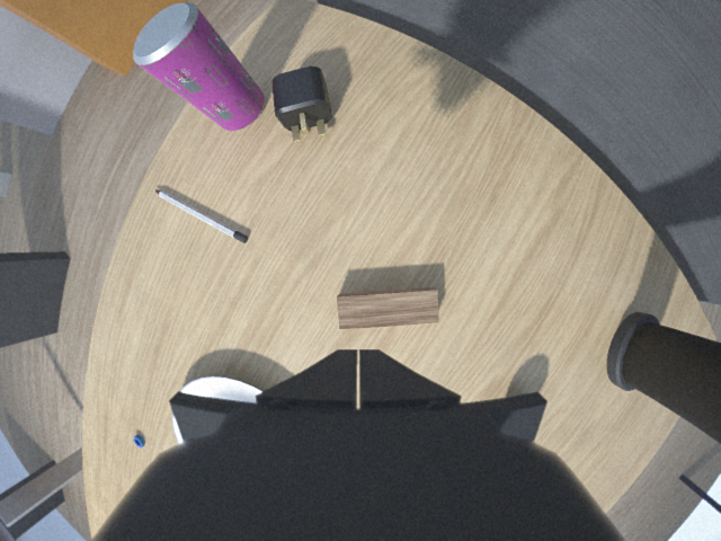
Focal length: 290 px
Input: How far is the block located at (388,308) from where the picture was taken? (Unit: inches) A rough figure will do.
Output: 9 inches
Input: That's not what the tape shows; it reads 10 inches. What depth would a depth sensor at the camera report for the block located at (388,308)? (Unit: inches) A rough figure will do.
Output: 10 inches
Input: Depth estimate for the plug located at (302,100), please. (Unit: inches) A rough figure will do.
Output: 9 inches
